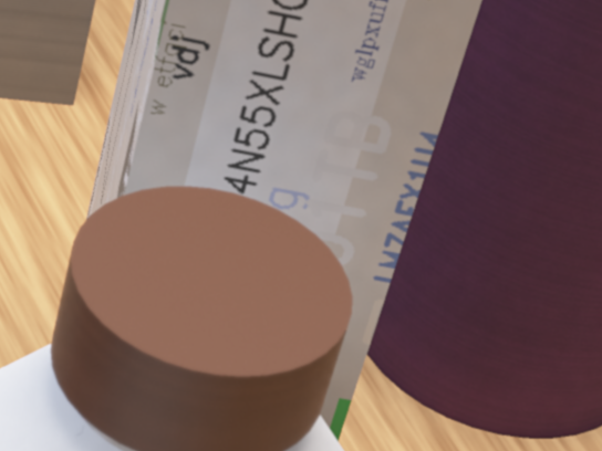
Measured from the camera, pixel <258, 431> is 25.9 cm away.
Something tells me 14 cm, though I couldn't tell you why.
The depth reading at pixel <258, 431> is 25.9 cm.
